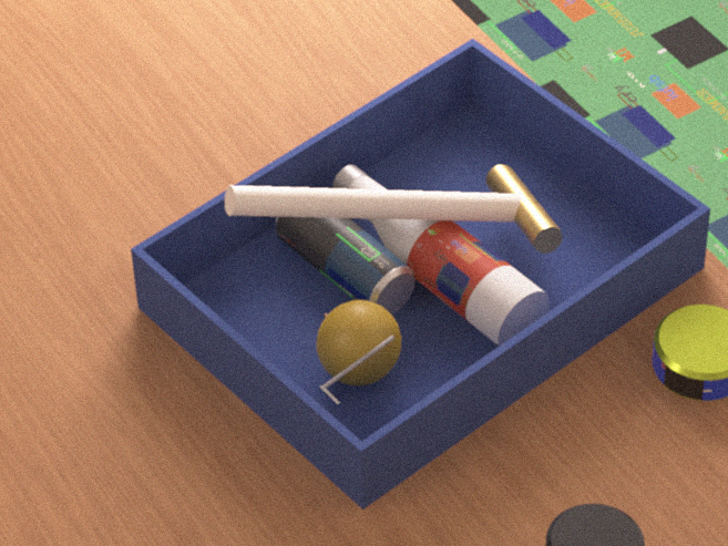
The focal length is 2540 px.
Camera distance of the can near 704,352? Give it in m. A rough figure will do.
About 2.1 m
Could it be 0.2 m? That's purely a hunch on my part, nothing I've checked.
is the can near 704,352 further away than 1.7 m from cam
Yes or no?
Yes
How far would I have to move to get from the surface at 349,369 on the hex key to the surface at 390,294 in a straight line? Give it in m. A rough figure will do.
About 0.1 m
